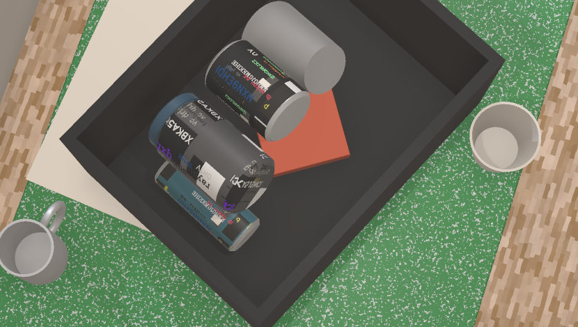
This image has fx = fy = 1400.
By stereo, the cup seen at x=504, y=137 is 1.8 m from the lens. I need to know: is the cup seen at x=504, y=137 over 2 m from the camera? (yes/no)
no

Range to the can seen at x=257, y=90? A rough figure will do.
approximately 1.7 m

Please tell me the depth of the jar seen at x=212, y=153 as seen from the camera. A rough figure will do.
approximately 1.7 m

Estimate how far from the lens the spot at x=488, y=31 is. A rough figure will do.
approximately 1.8 m

